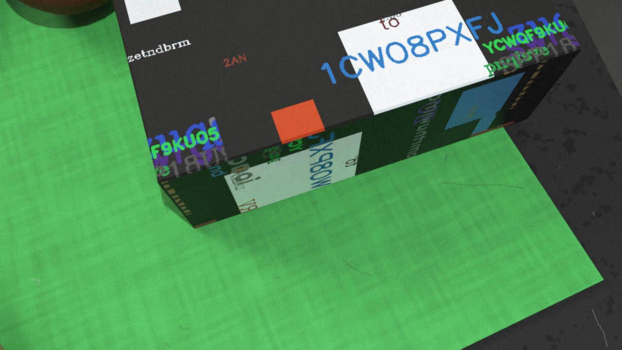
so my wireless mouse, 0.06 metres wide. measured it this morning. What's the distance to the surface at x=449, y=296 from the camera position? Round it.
0.22 metres.
